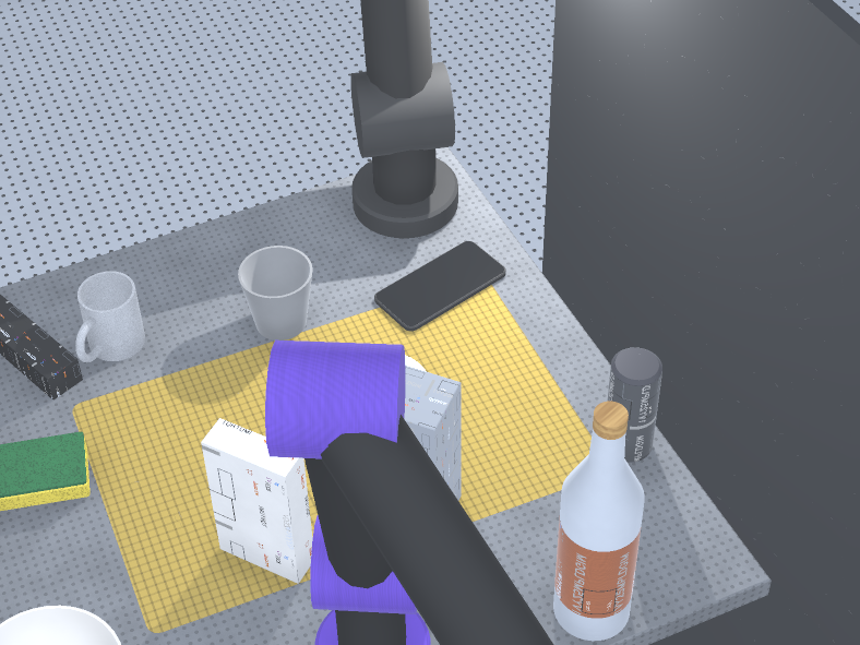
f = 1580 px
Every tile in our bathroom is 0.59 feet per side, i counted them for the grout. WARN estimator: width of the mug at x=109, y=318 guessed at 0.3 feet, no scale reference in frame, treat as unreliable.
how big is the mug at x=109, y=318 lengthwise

about 0.3 feet

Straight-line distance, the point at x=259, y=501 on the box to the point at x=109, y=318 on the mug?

about 1.2 feet

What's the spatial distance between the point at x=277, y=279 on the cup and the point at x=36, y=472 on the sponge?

about 1.2 feet

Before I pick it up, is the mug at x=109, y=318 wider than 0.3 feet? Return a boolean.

false

